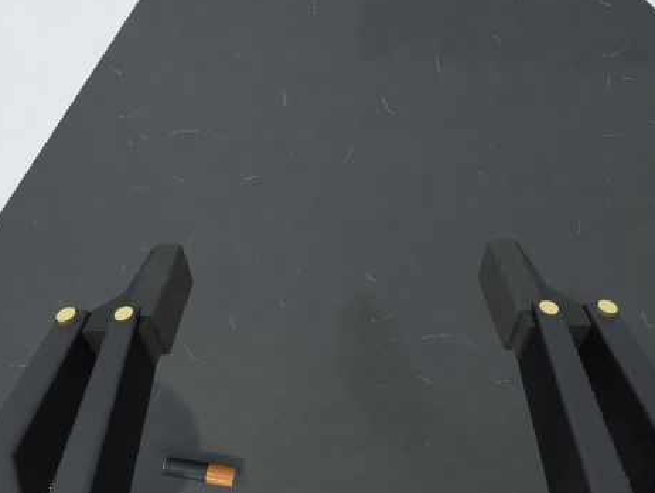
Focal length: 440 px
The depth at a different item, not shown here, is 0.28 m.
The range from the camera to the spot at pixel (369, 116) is 0.24 m.
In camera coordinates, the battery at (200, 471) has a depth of 0.272 m.
